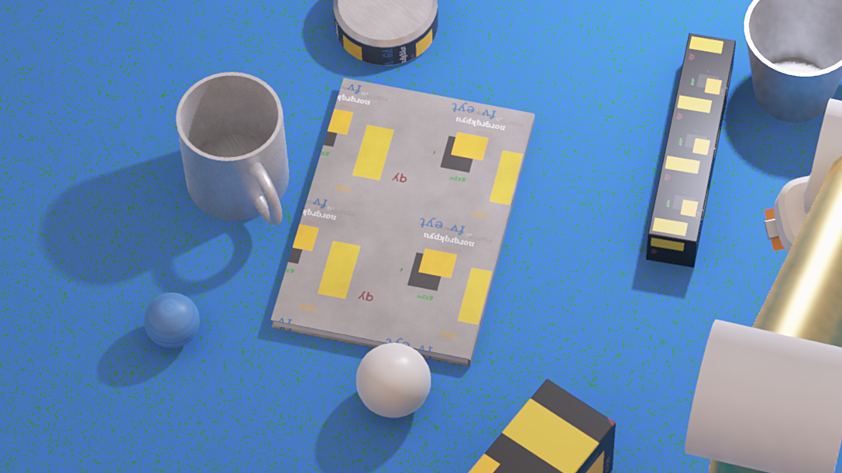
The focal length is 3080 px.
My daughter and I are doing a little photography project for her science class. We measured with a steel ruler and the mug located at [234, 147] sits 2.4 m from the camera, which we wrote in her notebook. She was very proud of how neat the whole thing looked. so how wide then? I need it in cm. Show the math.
Depth = 240.0 cm (from the question)
Edges: (182, 156), (285, 145)
Size in pixels = sqrt((285 - 182)**2 + (156 - 145)**2) = 104 px
True size = depth * size in pixels / focal length = 240.0 * 104 / 3080 = 8.1 cm
